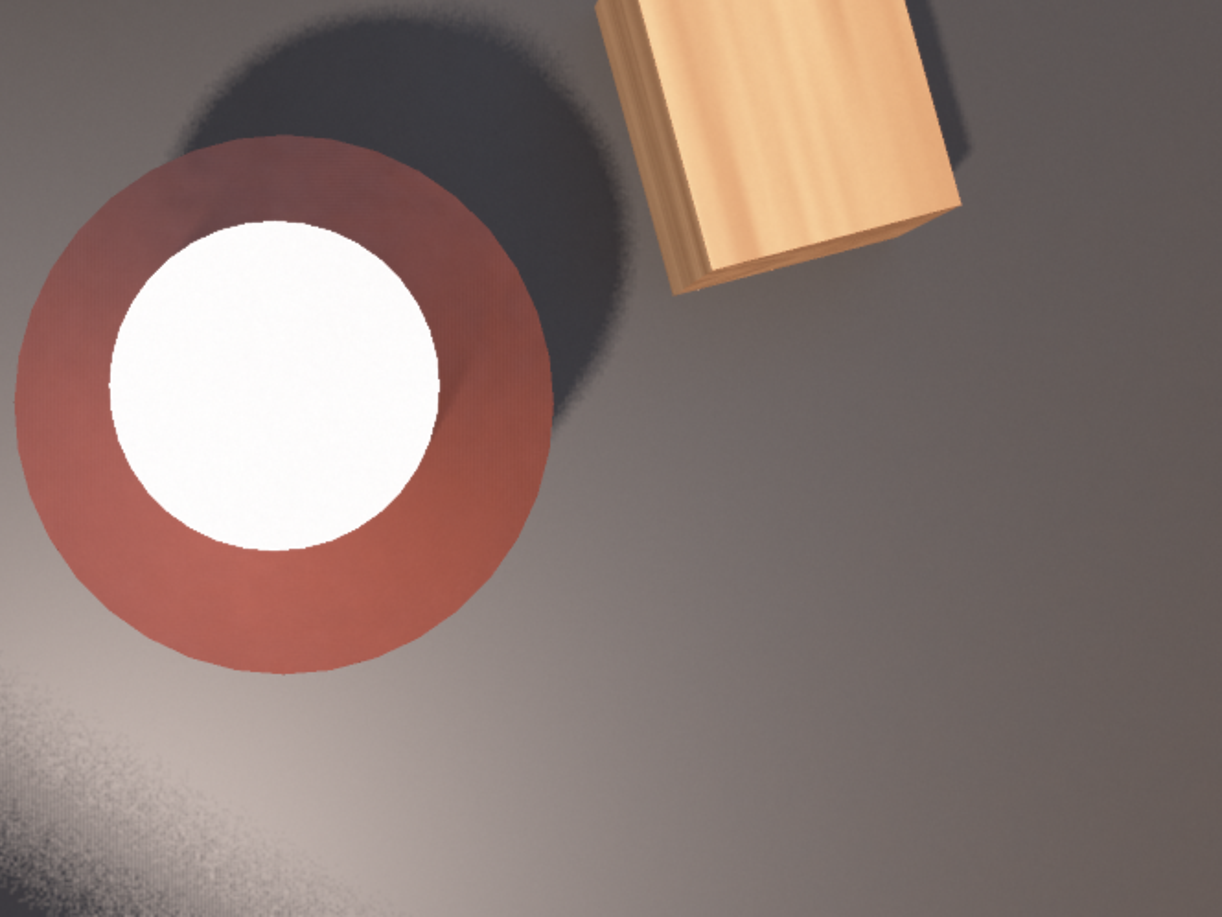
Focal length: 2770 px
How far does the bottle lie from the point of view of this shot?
253 millimetres.
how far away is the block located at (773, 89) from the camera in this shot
347 millimetres.
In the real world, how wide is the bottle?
56 millimetres.
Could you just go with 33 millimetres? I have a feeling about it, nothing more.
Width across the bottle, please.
56 millimetres.
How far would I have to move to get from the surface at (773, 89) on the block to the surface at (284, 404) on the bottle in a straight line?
118 millimetres.
